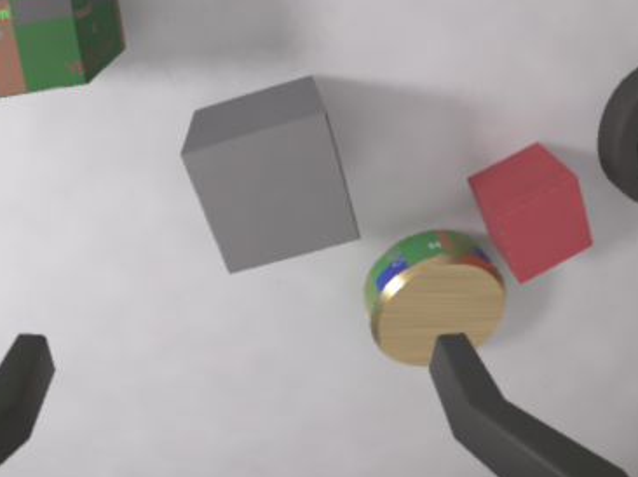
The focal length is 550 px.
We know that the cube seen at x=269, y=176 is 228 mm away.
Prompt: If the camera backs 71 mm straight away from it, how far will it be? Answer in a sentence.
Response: That would be 299 mm.

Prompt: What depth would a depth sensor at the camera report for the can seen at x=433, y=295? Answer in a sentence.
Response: The z-distance from the camera to the can seen at x=433, y=295 is 306 mm.

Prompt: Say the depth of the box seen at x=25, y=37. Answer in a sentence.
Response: The depth of the box seen at x=25, y=37 is 178 mm.

